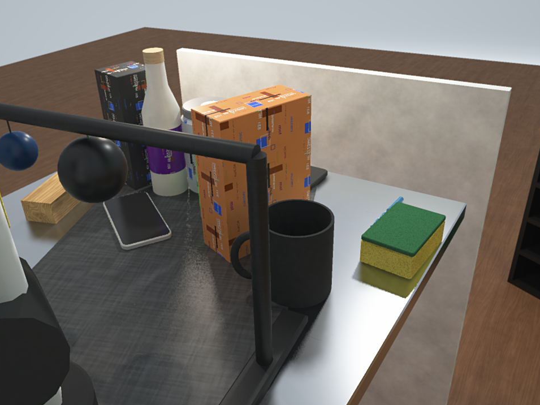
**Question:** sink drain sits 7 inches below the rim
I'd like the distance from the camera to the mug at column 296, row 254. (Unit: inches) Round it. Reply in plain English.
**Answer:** The camera sees the mug at column 296, row 254 at a depth of 23 inches.

